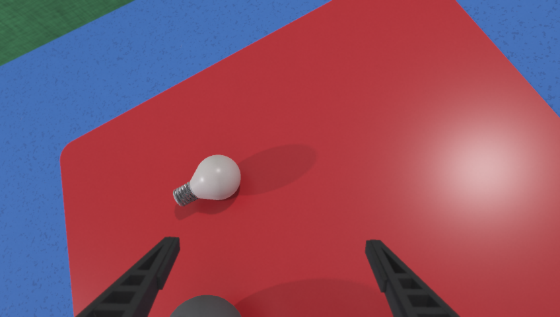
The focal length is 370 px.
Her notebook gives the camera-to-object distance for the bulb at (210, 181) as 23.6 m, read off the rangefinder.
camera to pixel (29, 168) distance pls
33.3 centimetres
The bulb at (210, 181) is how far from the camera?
It looks closer to 23.6 centimetres, so I'd double-check that 23.6 m.
